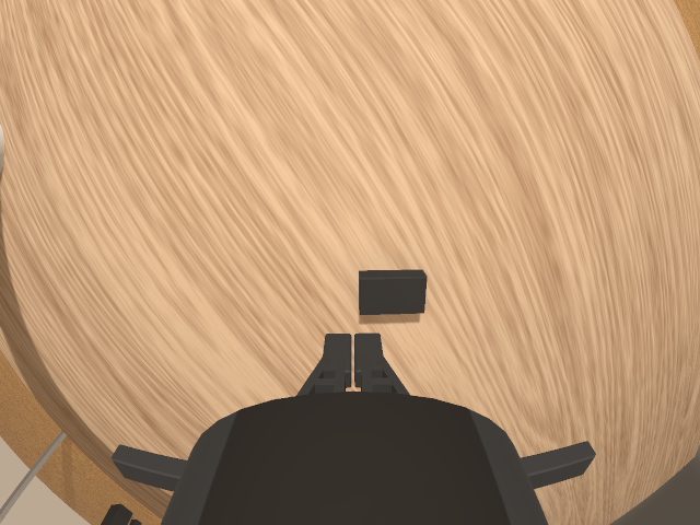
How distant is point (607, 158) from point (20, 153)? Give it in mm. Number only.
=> 654
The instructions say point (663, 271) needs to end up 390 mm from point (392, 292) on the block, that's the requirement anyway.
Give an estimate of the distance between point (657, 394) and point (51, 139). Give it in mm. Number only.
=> 922
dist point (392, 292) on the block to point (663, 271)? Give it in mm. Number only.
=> 367
